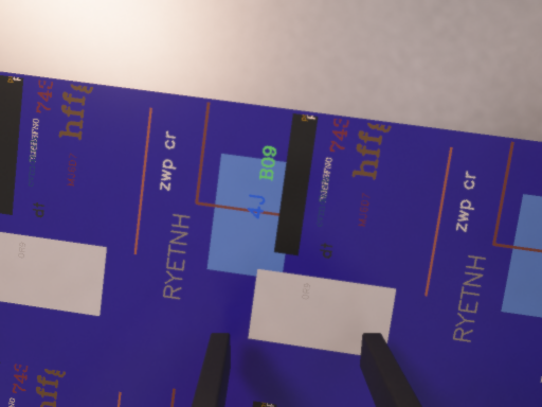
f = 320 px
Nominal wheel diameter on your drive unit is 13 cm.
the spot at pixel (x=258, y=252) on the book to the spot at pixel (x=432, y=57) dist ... 9 cm.
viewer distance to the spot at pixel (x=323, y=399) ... 11 cm.
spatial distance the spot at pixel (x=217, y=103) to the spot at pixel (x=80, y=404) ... 12 cm.
